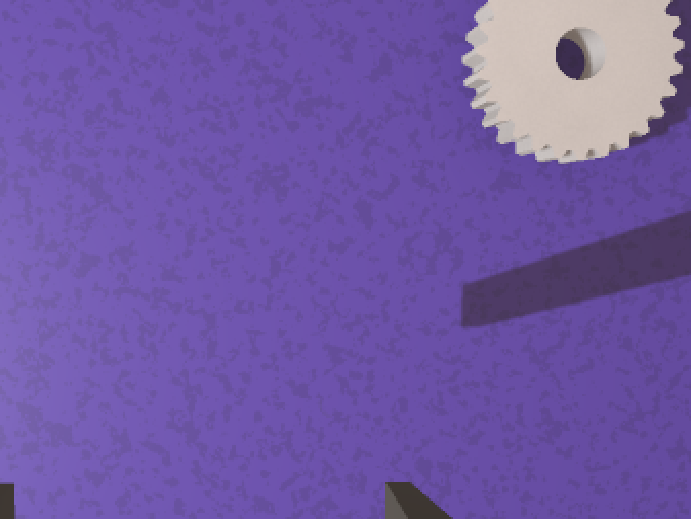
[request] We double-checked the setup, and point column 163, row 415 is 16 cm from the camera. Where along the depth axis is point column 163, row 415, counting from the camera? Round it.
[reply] 16 cm
